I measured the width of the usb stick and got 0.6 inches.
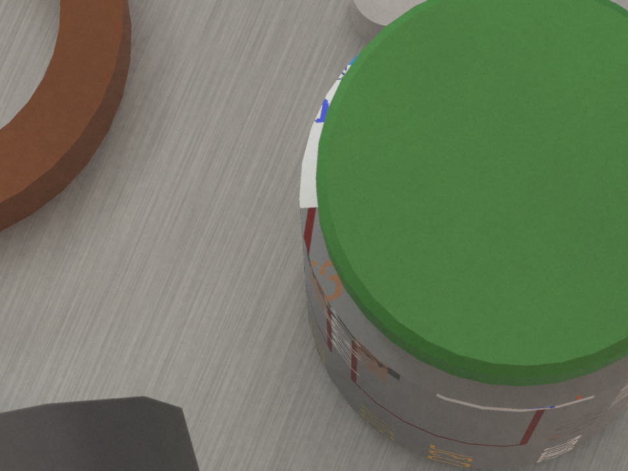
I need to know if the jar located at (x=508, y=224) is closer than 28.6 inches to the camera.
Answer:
Yes
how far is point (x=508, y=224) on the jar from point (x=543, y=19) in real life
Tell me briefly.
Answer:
The distance is about 1.7 inches.
